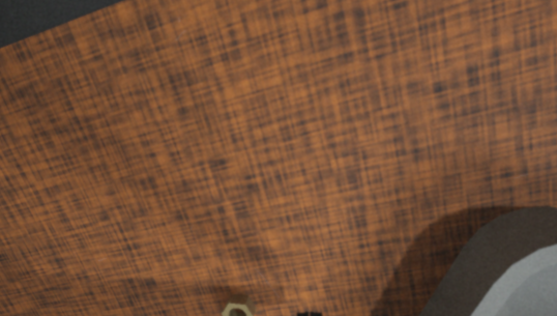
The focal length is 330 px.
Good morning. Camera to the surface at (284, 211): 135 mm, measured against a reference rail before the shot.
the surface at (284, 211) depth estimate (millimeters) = 135
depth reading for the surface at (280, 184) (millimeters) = 132
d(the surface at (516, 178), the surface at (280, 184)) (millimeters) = 86
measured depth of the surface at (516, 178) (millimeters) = 119
